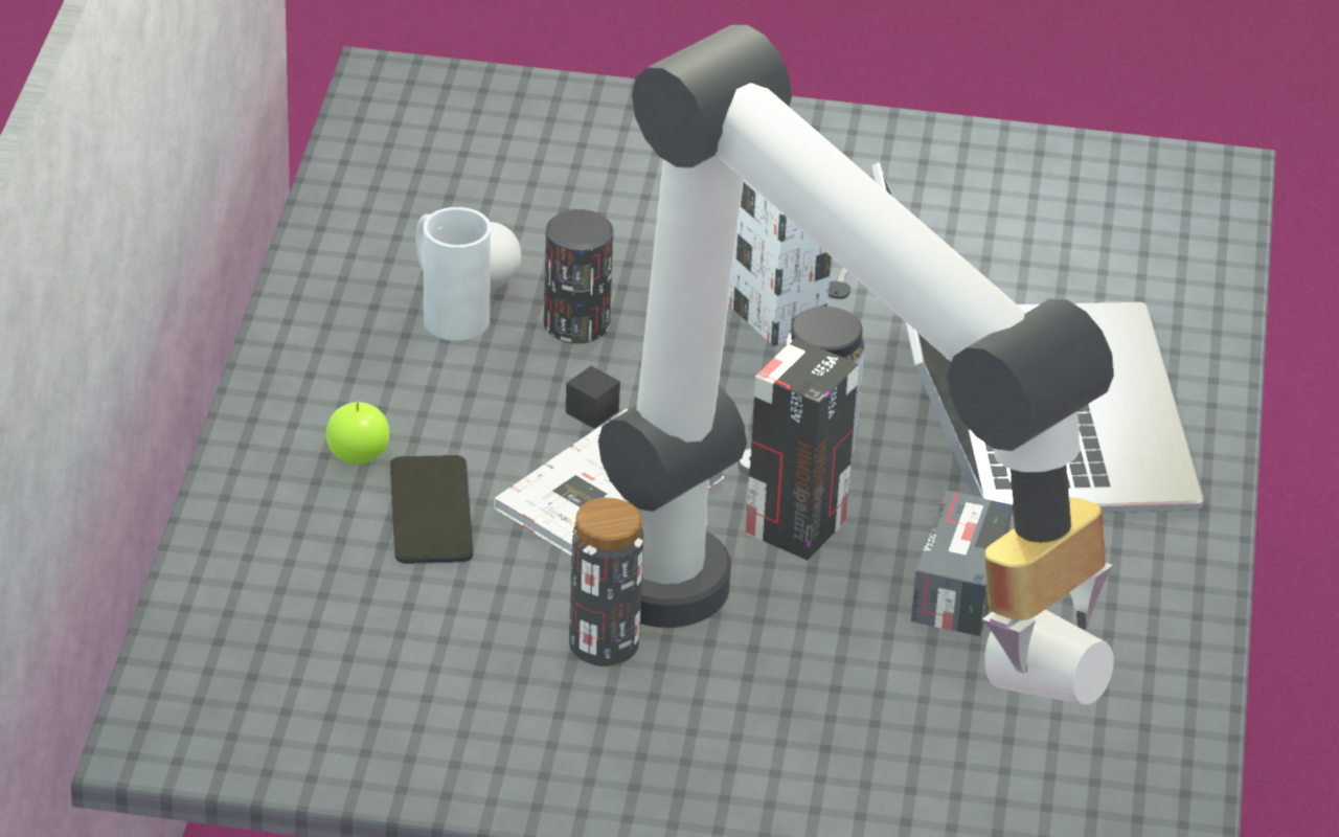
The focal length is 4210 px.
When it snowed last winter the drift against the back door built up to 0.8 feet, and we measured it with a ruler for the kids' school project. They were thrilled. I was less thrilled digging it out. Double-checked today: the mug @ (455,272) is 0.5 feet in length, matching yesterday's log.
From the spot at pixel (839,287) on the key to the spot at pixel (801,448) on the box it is 1.7 feet.
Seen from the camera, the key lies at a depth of 16.2 feet.
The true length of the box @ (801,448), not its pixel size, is 0.8 feet.
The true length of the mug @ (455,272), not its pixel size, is 0.5 feet.
